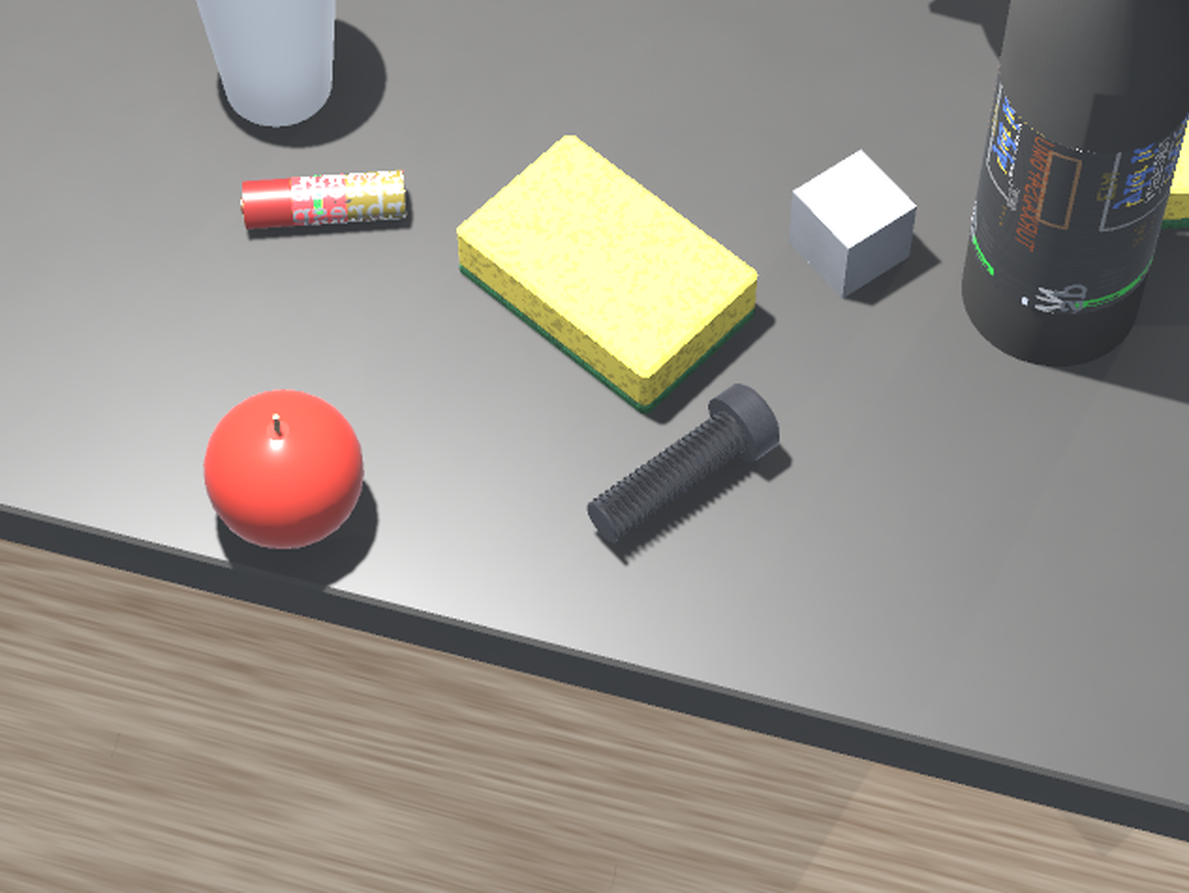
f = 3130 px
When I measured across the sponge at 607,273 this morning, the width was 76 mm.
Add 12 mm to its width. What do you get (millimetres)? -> Going by the figure you gave, it's 88 mm.
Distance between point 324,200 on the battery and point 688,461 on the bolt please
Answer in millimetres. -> I get 204 mm.
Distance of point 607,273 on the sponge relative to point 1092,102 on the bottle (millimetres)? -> 234 mm
